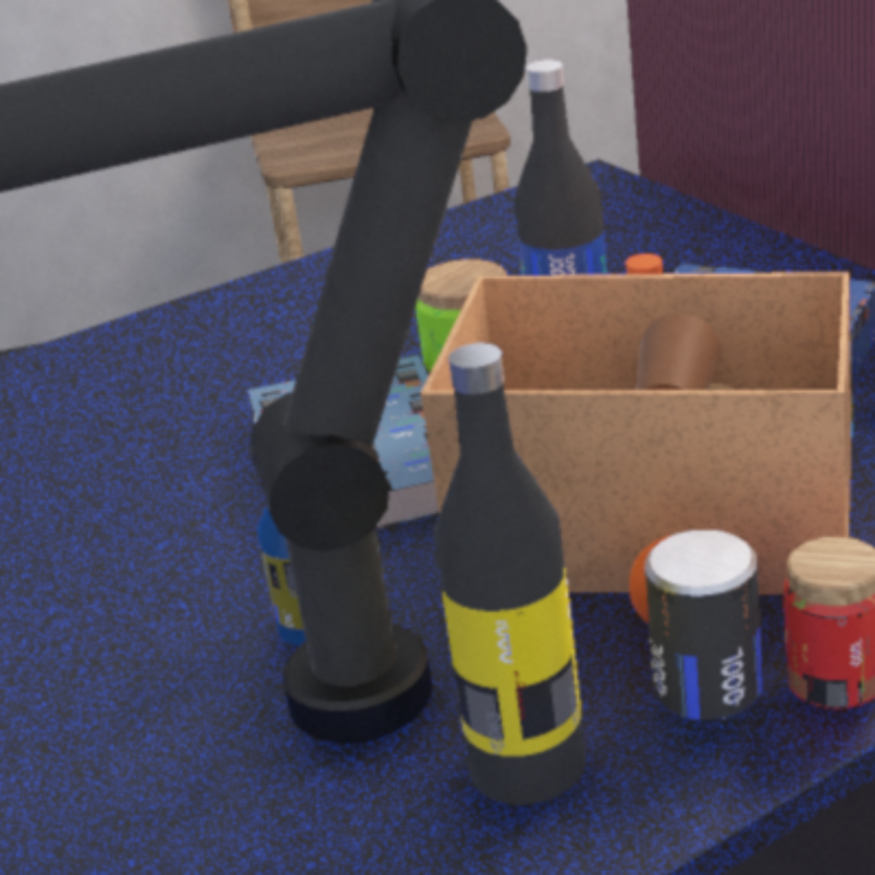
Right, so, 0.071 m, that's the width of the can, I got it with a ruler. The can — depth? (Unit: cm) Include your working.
Actual size ≈ 7.1 cm (given)
Edge pixels: (649, 628), (759, 623)
Size in the image = √((759 − 649)² + (628 − 623)²) = 110 px
Focal length ≈ 1710 px
Depth = focal length × actual size ÷ size in the image = 1710 × 7.1 ÷ 110 = 110.4 cm
